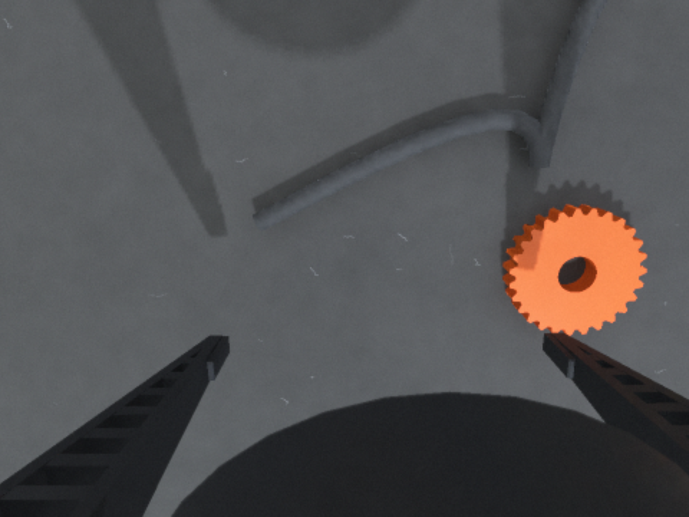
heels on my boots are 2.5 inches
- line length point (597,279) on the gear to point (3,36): 8.5 inches
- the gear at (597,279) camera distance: 6.3 inches
